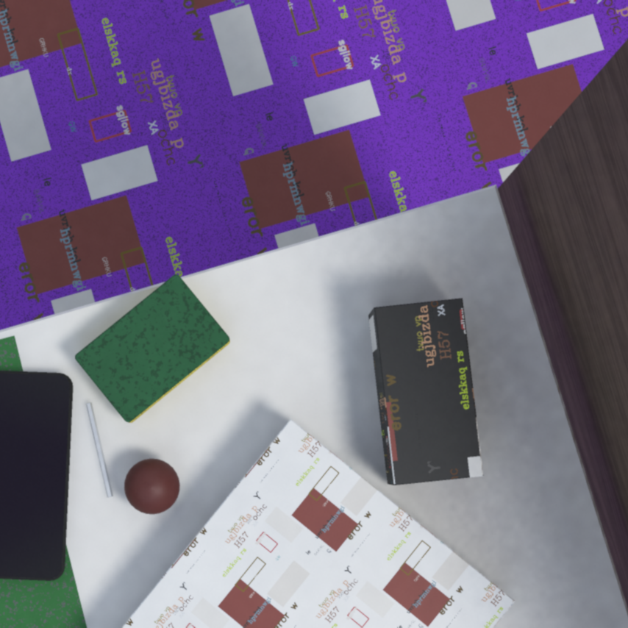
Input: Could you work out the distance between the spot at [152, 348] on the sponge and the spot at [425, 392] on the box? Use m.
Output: ~0.21 m
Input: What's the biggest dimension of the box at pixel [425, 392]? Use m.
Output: ~0.13 m
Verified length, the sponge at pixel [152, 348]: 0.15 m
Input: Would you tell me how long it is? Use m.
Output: 0.15 m
